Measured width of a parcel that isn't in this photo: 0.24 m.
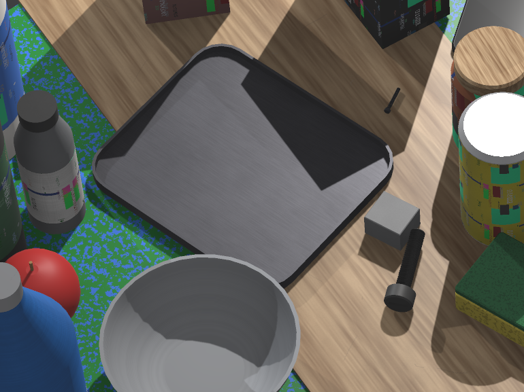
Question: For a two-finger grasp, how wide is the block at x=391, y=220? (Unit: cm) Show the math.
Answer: Distance from the camera ~ 280.4 cm
Edge pixels: (369, 209), (410, 230)
Size in the image = sqrt((410 - 369)**2 + (230 - 209)**2) = 46 px
Focal length ~ 3650 px
Actual size = distance from the camera * size in the image / focal length = 280.4 * 46 / 3650 = 3.5 cm
